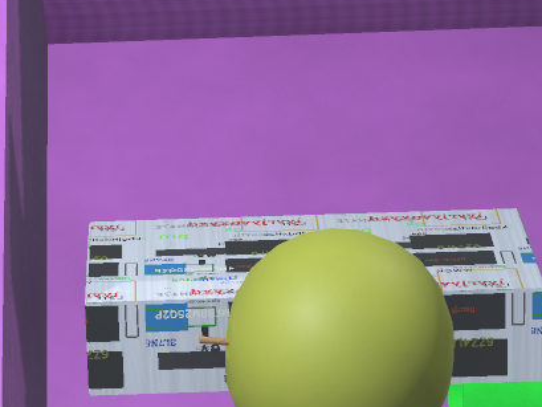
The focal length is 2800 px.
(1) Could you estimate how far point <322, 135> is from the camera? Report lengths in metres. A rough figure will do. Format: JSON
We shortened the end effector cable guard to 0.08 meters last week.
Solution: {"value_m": 1.22}
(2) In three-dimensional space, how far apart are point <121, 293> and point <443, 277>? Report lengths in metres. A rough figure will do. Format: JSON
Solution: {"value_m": 0.12}
